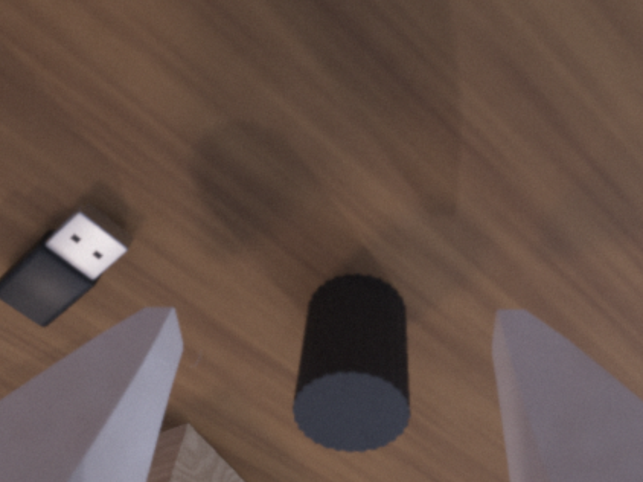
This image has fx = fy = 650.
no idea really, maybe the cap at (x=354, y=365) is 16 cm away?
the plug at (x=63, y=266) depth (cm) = 13.6
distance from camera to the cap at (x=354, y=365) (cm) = 11.8
